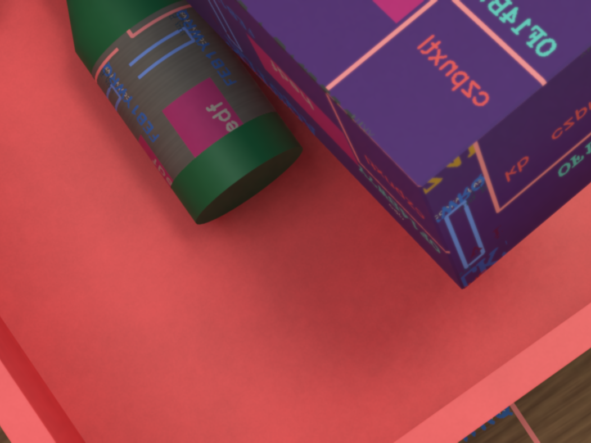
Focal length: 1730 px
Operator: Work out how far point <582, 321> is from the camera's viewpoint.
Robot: 498mm
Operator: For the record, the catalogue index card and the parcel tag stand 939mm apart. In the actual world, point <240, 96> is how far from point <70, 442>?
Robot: 132mm
